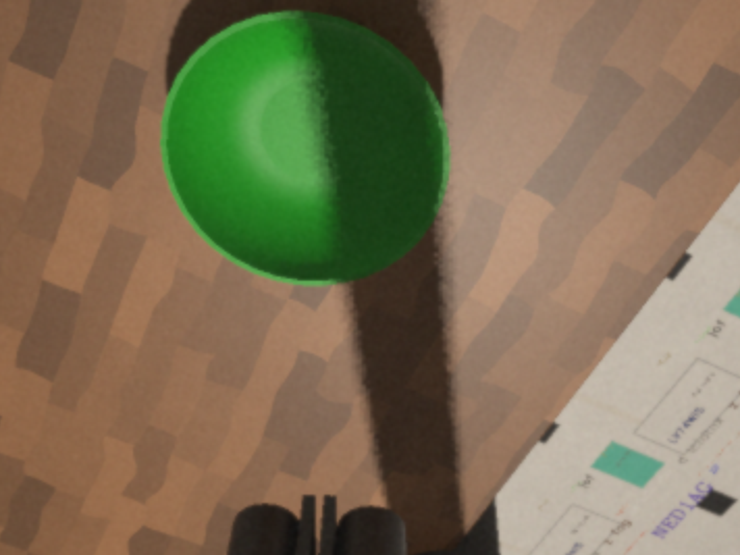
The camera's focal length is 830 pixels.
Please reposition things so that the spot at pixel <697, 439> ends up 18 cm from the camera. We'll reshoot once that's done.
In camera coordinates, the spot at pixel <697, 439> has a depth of 150.7 cm.
